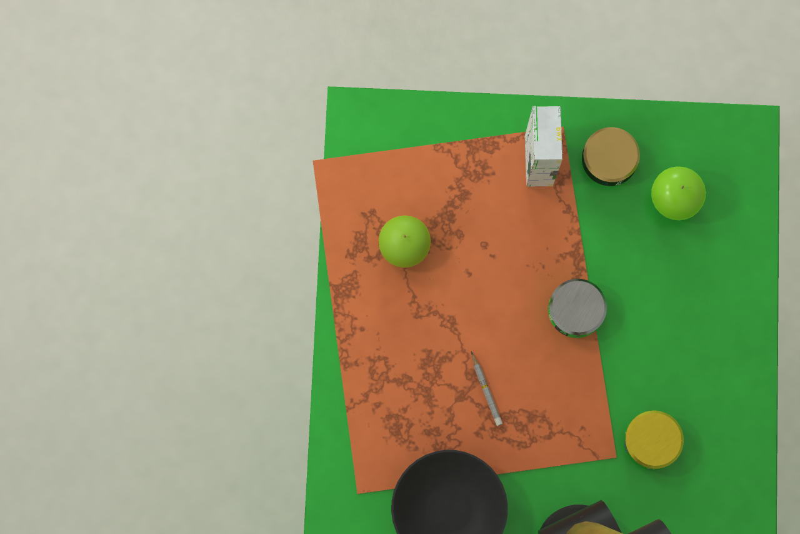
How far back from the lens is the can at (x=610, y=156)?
2.72 m.

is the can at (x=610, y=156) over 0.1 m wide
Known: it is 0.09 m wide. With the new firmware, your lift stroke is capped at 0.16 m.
No.

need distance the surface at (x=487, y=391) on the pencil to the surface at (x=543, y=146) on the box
0.4 m.

